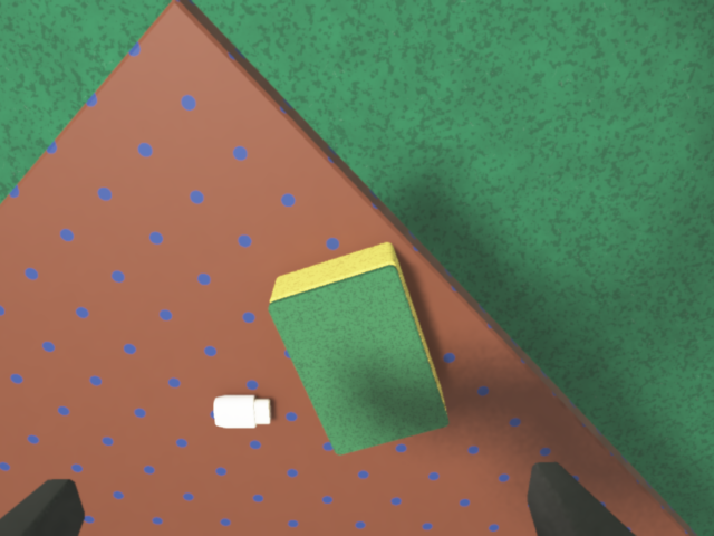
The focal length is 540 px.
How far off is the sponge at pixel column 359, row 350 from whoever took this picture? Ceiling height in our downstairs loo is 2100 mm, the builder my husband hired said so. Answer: approximately 302 mm
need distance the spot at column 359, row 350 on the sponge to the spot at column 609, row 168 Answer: approximately 917 mm
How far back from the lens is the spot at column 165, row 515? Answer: approximately 406 mm
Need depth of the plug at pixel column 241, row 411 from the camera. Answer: approximately 350 mm
